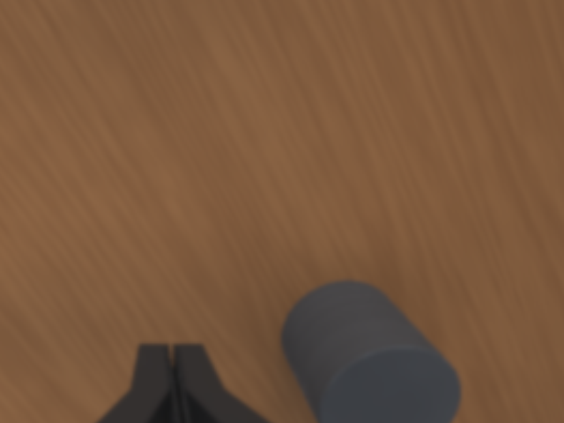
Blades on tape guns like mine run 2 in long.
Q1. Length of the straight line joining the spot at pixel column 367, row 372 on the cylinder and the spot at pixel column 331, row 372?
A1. about 0.3 in

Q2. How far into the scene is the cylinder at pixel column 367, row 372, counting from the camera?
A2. about 5 in

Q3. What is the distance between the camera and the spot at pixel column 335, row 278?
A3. about 6.2 in

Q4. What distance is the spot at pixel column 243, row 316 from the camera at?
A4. about 6.1 in

